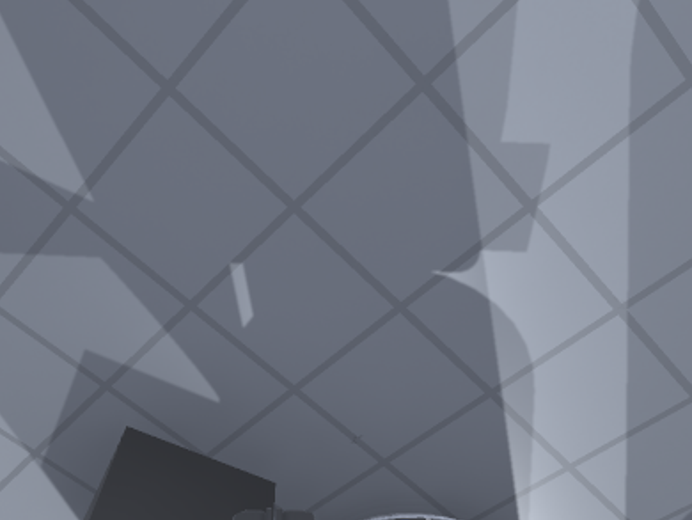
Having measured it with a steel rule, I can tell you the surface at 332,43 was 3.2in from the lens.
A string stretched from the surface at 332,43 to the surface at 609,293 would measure 2.4in.
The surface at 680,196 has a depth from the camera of 3.7in.
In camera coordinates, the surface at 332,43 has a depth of 3.2in.
